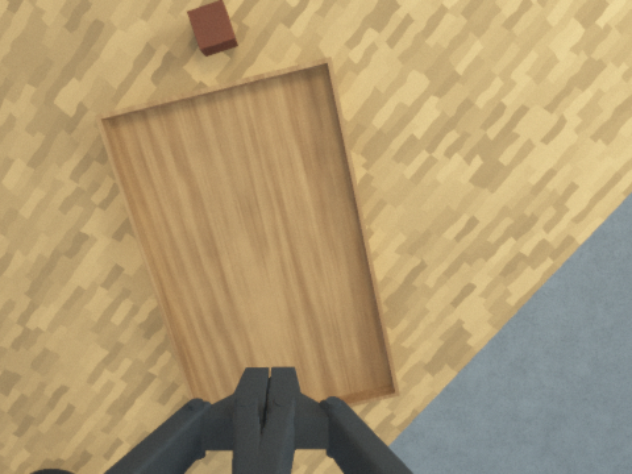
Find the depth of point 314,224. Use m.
0.367 m.
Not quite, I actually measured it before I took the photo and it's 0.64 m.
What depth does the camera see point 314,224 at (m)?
0.64 m.
